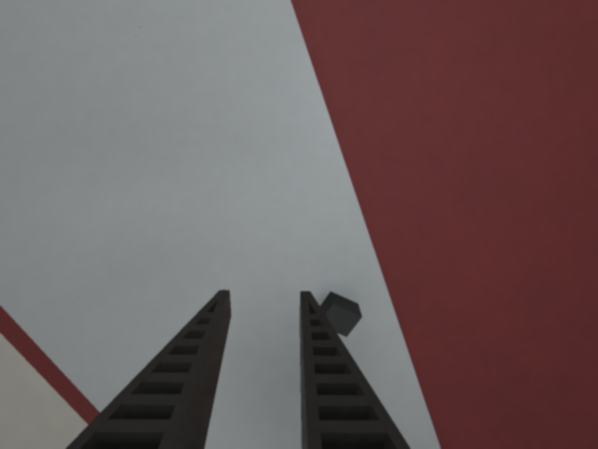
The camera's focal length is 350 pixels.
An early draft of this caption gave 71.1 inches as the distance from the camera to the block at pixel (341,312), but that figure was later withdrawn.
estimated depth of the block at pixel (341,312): 11.6 inches
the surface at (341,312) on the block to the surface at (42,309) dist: 10.3 inches
